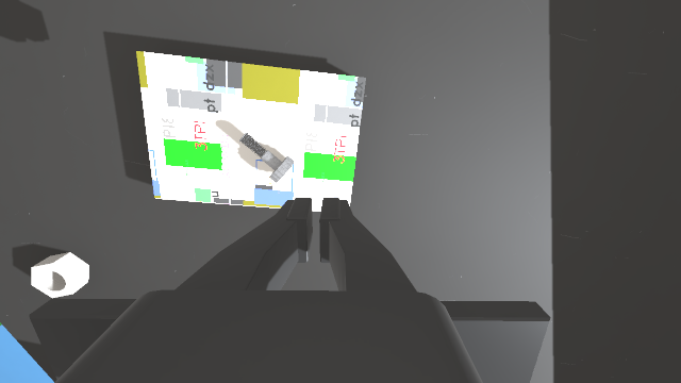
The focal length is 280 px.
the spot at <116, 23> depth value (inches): 9
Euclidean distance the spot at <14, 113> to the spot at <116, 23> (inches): 5
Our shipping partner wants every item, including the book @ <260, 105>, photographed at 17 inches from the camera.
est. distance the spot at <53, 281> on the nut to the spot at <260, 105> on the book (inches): 11.6
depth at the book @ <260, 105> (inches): 9.1
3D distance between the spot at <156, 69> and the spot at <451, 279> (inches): 14
